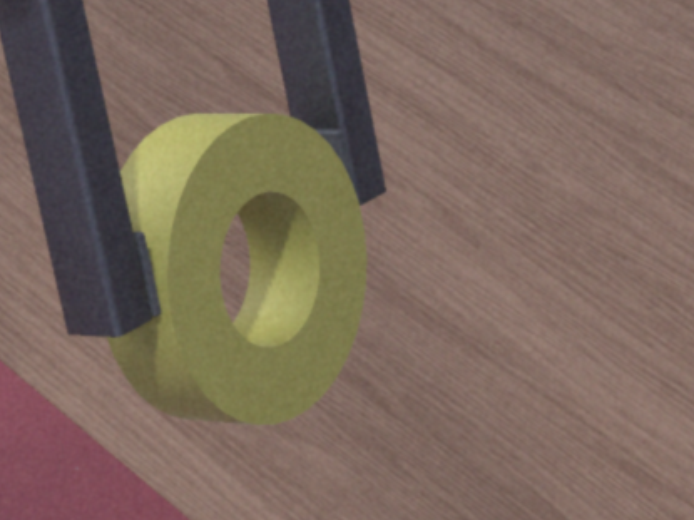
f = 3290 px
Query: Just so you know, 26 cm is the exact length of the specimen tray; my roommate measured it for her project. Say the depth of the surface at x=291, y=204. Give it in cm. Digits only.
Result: 68.2
